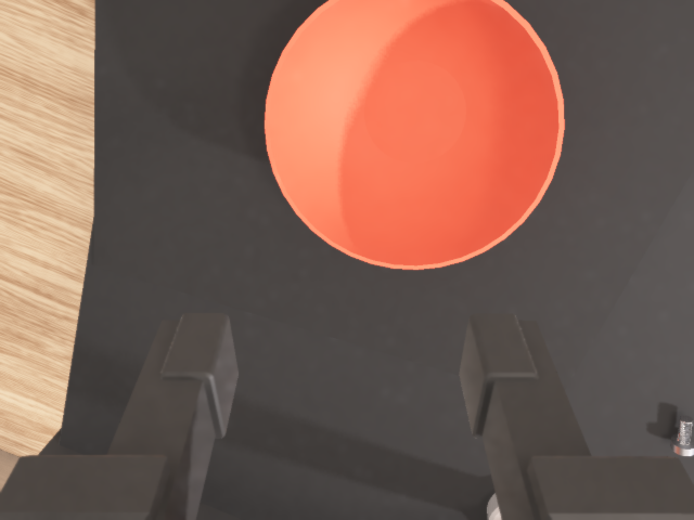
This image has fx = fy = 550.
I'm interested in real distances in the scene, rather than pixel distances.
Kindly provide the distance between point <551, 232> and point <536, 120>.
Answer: 108 millimetres
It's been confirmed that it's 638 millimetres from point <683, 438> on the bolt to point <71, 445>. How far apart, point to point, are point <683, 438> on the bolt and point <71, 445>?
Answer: 638 millimetres
